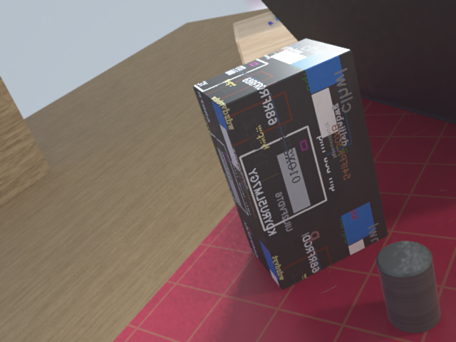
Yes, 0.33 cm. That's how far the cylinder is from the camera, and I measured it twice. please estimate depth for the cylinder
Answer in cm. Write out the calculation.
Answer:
0.33 cm can't be right, so I'll go by the picture.
True span ≈ 6.0 cm
Opposite edges: (401, 242), (416, 332)
Span in pixels = √((416 - 401)² + (332 - 242)²) = 91 px
Focal length ≈ 500 px
Depth = focal length × true span / span in pixels = 500 × 6.0 / 91 = 33.0 cm
